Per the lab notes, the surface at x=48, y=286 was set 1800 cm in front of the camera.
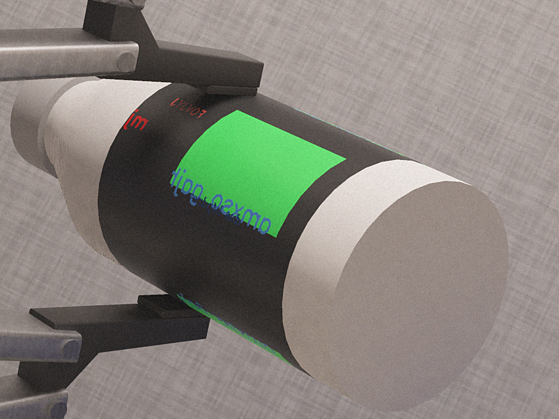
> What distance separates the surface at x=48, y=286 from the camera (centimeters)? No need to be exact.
1800 cm can't be right. It looks like about 68 cm.
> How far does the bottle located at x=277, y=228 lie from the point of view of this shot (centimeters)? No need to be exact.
41 cm
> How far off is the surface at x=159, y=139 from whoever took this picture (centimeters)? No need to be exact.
45 cm
